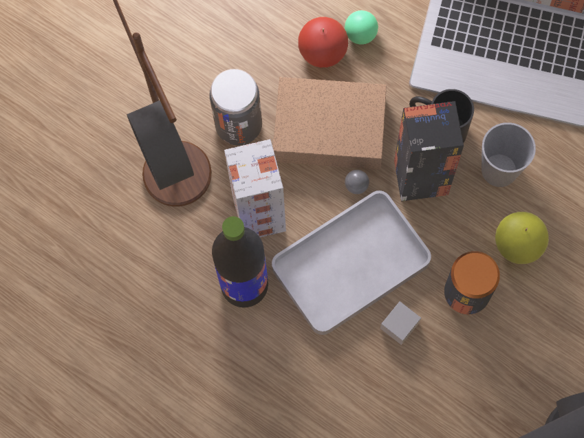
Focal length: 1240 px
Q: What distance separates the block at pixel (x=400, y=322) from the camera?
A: ~6.3 feet
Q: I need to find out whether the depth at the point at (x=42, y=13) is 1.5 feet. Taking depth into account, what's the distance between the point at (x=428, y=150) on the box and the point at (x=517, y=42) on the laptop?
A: ~1.3 feet
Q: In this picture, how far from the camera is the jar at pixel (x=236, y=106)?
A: ~6.3 feet
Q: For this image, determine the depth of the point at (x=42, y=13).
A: ~7 feet
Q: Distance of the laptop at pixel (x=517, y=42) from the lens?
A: ~6.9 feet
